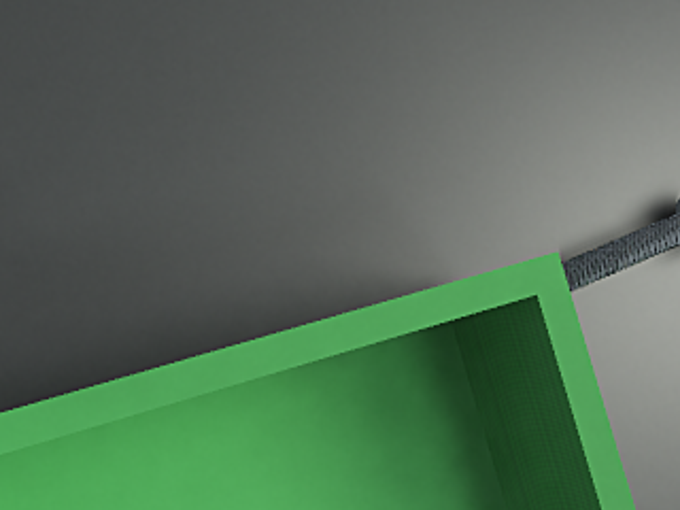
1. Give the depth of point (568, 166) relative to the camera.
Maybe 28.7 centimetres.
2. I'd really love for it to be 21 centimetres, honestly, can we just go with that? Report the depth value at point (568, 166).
It's 28.7 centimetres away.
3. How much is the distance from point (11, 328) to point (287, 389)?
roughly 6.6 centimetres
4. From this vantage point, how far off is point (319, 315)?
Somewhere near 26.2 centimetres.
